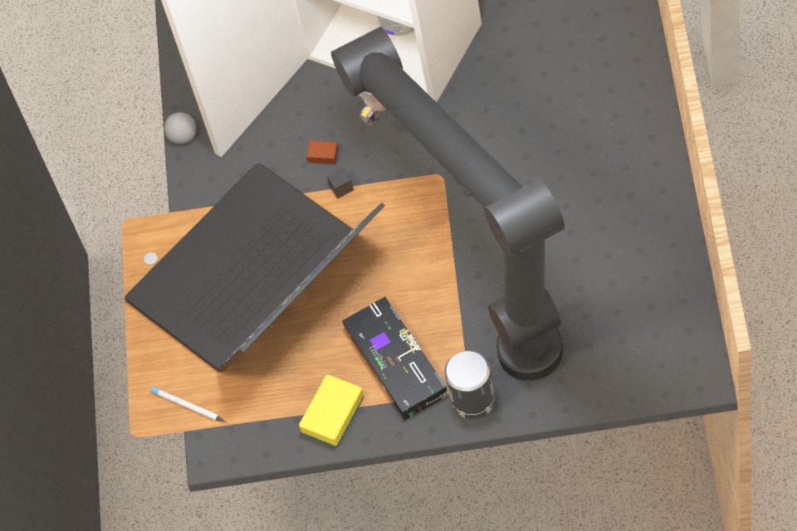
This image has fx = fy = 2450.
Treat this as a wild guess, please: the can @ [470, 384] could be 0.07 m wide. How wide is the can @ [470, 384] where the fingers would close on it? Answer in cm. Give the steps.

Depth ≈ 394.7 cm
Edges: (448, 389), (491, 380)
Size in pixels = sqrt((491 - 448)^2 + (389 - 380)^2) = 44 px
Real size = depth * size in pixels / focal length = 394.7 * 44 / 2450 = 7.1 cm
